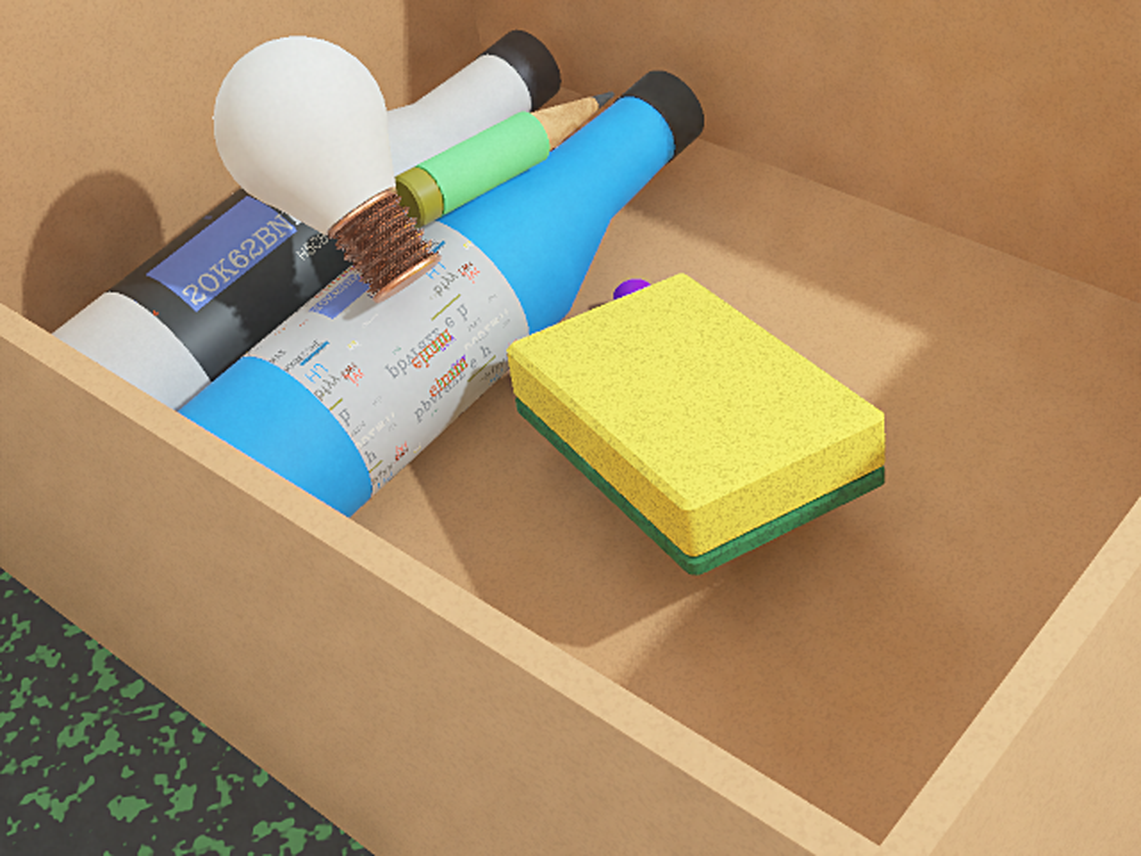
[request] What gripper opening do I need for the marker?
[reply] 1.7 centimeters
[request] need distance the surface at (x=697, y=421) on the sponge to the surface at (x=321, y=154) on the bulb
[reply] 13.4 centimeters
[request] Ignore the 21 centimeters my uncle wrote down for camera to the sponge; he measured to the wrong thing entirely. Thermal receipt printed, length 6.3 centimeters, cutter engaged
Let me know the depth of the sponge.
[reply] 45.8 centimeters
